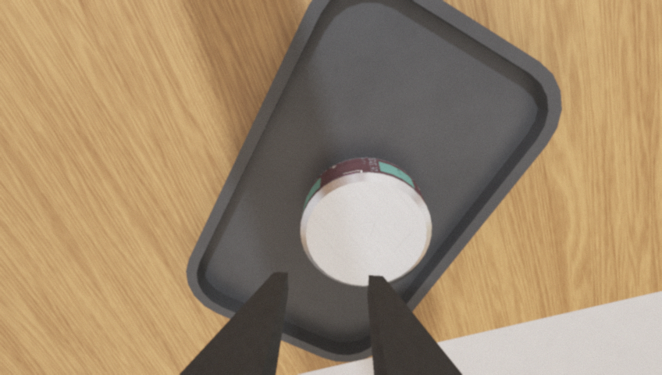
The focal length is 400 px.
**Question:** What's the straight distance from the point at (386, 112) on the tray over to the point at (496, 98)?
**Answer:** 7 centimeters

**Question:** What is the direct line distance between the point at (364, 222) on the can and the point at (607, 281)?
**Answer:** 20.9 centimeters

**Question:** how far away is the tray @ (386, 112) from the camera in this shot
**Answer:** 26 centimeters

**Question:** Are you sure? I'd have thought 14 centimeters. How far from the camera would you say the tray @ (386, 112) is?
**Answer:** 26 centimeters

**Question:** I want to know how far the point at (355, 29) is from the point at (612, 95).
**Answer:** 16.8 centimeters

